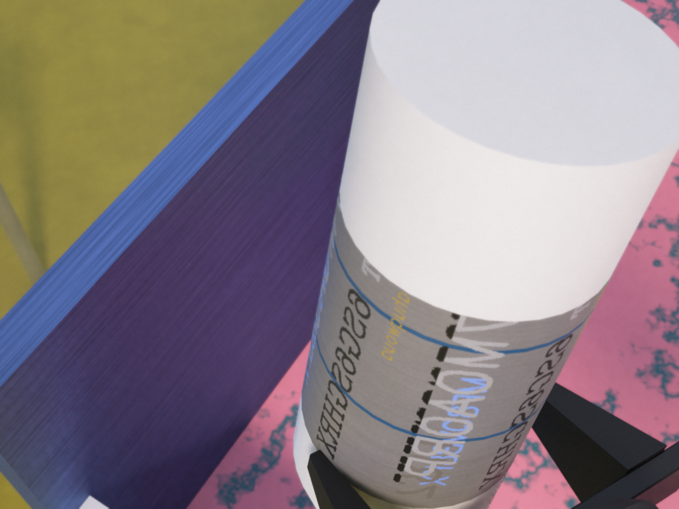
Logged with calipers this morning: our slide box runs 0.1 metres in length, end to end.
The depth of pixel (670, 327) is 0.67 metres.
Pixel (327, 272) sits 0.21 metres from the camera.
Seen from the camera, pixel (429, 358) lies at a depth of 0.19 metres.
